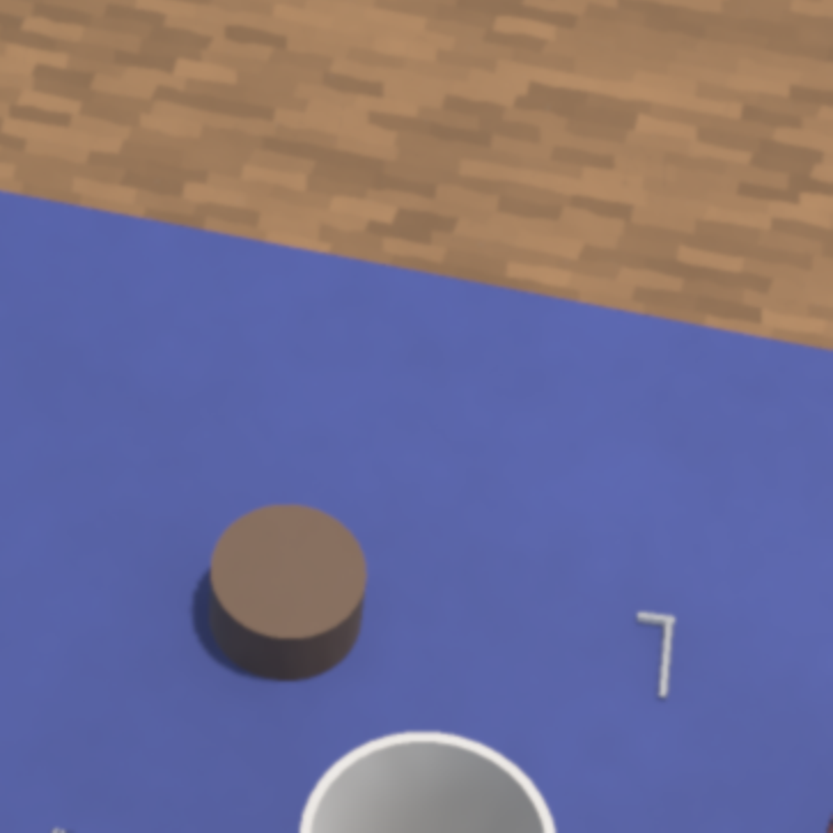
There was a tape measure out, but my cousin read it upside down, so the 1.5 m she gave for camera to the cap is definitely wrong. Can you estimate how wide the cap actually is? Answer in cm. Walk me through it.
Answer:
Distance ≈ 136.5 cm
Edges: (209, 593), (363, 593)
Size in the image = 363 - 209 = 154 px
Focal length ≈ 4070 px
True size = distance · size in the image / focal length = 136.5 · 154 / 4070 = 5.2 cm
